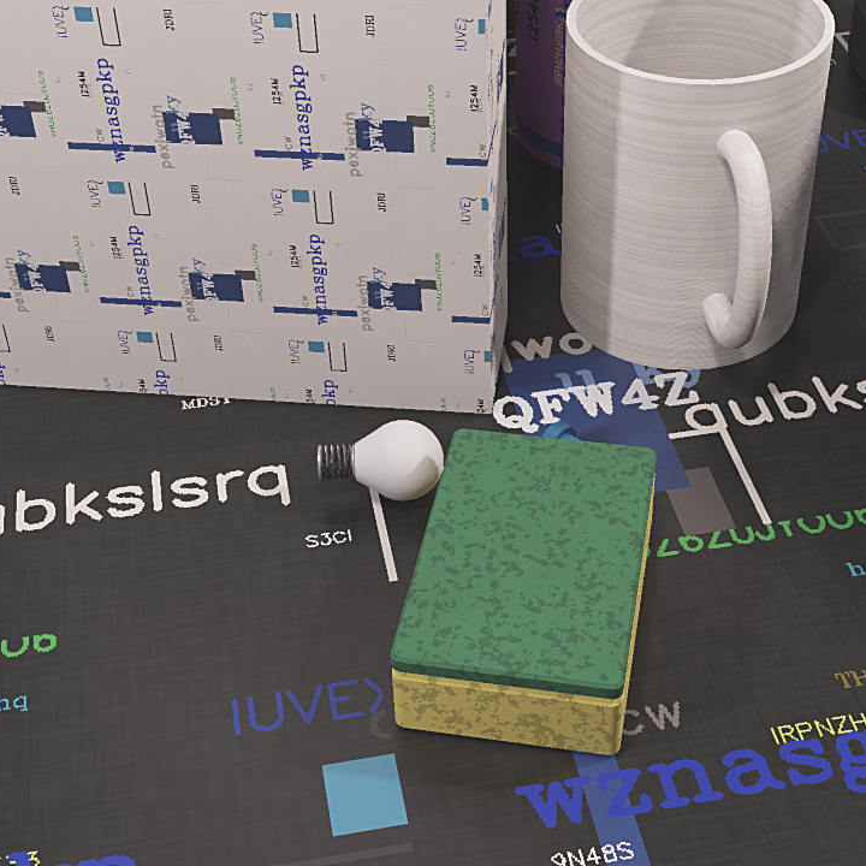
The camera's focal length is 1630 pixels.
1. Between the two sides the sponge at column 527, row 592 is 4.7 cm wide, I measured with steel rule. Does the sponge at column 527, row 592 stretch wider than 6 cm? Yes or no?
No
